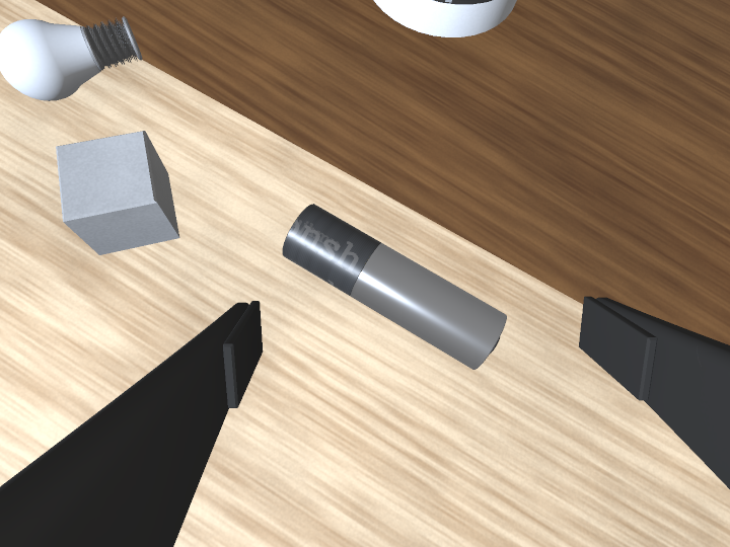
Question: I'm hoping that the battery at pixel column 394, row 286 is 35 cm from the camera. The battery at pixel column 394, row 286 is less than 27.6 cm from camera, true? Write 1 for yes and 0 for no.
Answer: 1

